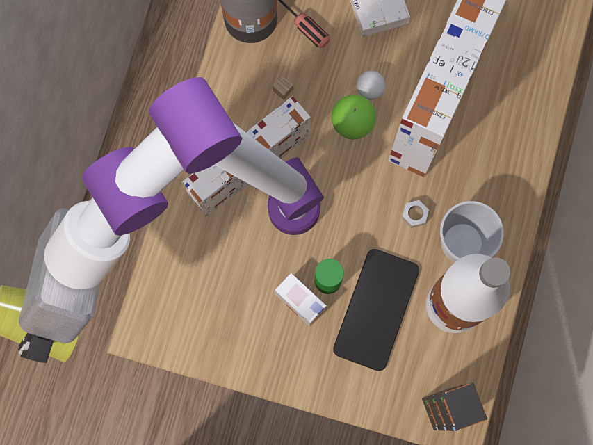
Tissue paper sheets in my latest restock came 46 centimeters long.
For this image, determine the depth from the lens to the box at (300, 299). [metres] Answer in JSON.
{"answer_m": 1.32}
